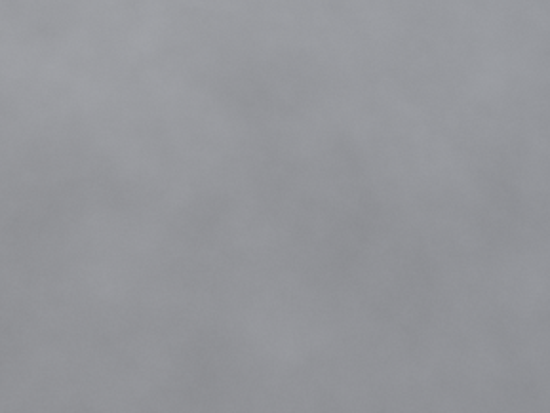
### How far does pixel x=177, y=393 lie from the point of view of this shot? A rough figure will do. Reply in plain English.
Maybe 29 cm.

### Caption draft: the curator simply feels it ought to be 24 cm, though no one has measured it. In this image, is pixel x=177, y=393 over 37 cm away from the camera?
no

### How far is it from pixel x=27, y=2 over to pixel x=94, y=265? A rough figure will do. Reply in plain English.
I'd say 11 cm.

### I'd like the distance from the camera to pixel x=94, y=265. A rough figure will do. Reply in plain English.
Maybe 30 cm.

